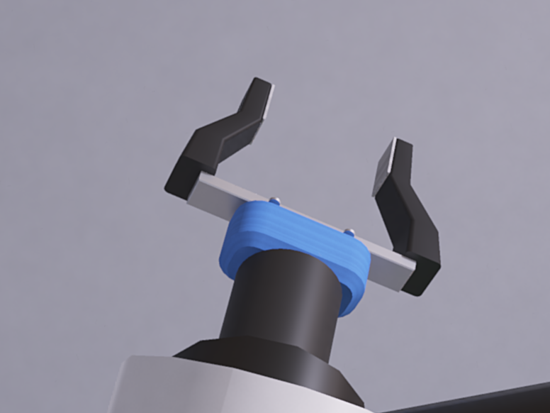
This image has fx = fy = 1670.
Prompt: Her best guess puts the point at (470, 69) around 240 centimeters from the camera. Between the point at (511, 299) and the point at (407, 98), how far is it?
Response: 26.9 centimeters

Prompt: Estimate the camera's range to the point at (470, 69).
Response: 199.2 centimeters

